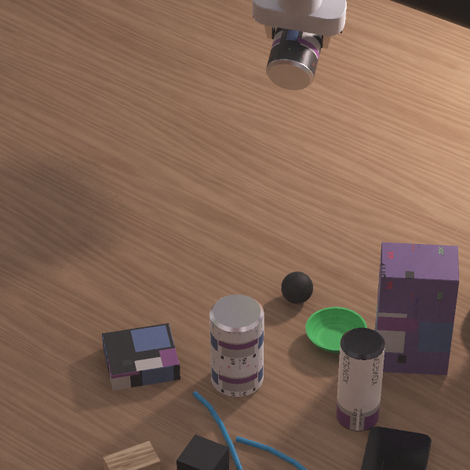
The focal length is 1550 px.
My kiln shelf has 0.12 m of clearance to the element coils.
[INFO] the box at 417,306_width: 0.1 m
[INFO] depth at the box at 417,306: 1.9 m
